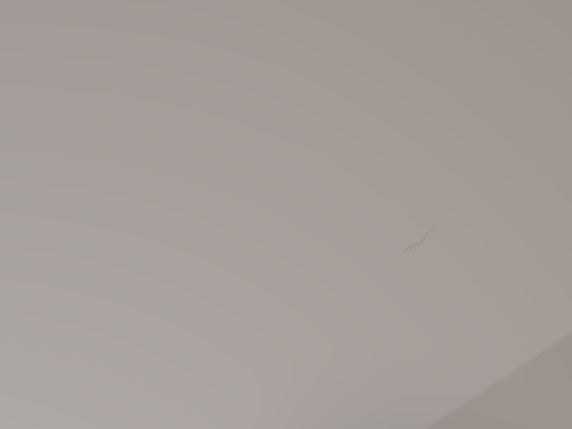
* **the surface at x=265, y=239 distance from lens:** 26.1 centimeters
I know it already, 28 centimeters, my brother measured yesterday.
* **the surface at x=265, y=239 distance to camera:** 28 centimeters
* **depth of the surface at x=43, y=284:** 28.5 centimeters
